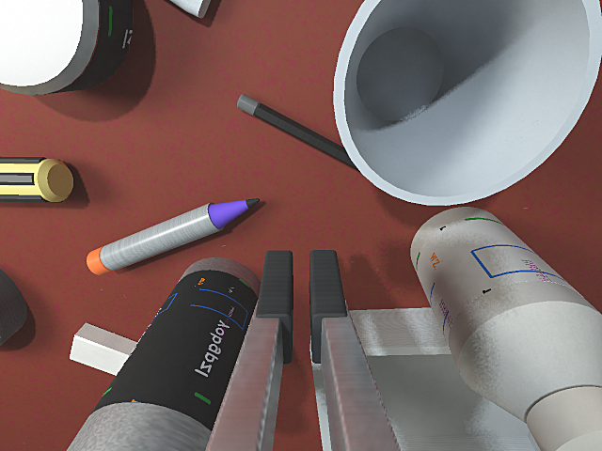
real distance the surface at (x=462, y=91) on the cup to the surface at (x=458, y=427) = 29 centimetres
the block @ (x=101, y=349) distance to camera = 25 centimetres
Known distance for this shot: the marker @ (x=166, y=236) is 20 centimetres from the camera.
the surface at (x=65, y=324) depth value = 27 centimetres
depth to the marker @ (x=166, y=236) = 20 centimetres
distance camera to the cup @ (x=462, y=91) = 14 centimetres
